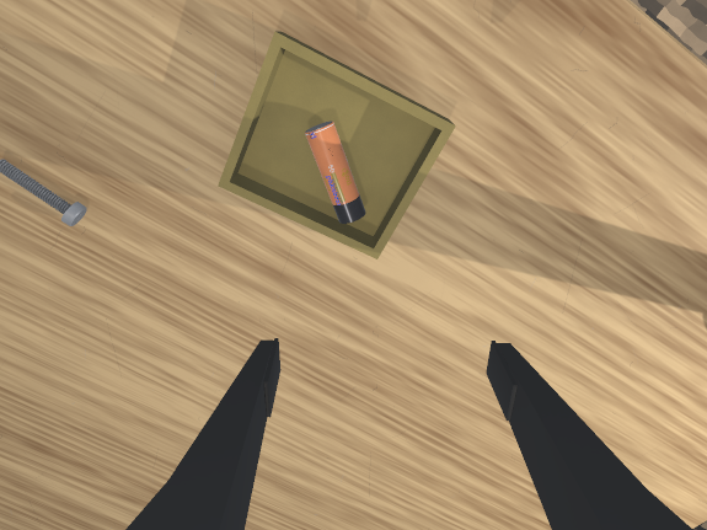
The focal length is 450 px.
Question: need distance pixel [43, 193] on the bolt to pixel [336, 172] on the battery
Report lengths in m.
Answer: 0.224 metres.

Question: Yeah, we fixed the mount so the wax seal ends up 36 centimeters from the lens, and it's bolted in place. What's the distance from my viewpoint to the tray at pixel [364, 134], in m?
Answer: 0.313 metres.

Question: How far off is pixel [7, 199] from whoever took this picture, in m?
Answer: 0.346 metres.

